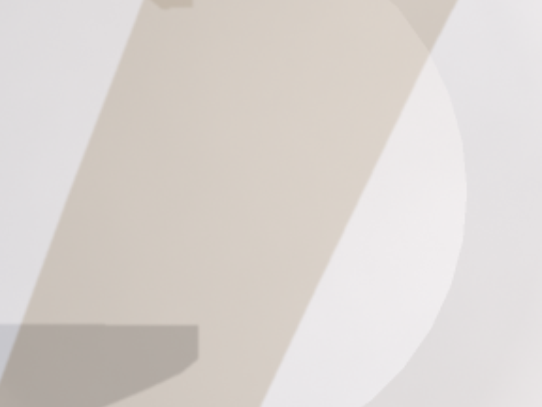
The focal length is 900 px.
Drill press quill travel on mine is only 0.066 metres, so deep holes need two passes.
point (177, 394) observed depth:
0.251 metres
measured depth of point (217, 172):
0.241 metres
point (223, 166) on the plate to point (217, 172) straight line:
0.002 metres
